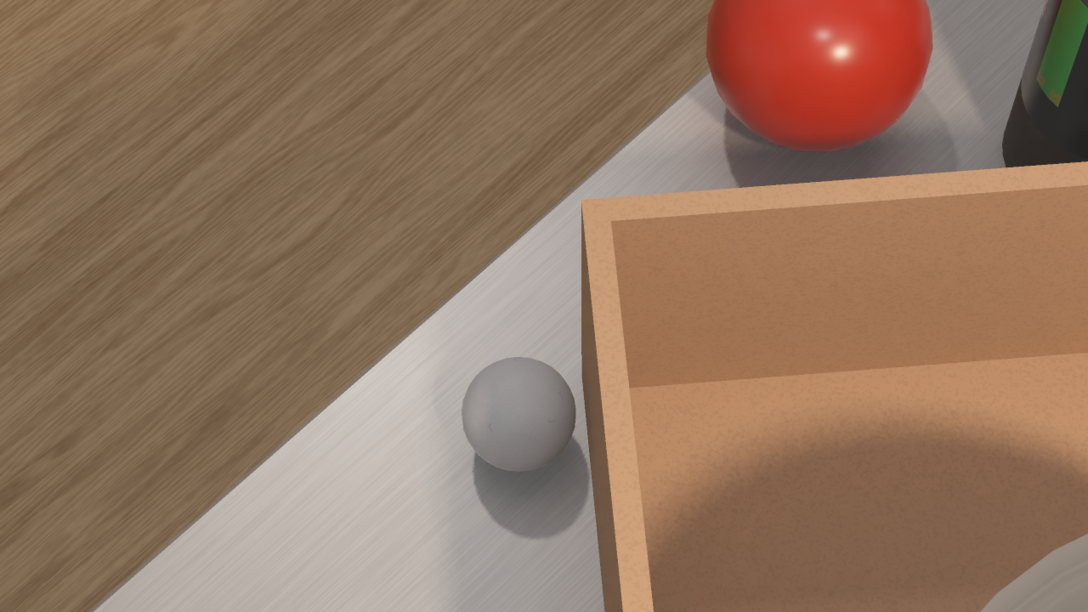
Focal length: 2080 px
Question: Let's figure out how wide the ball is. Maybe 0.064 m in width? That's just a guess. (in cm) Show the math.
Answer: Distance from the camera: about 71.3 cm
Edges: (461, 414), (575, 414)
Size in the image = 575 - 461 = 114 px
Actual size = distance from the camera * size in the image / focal length = 71.3 * 114 / 2080 = 3.9 cm
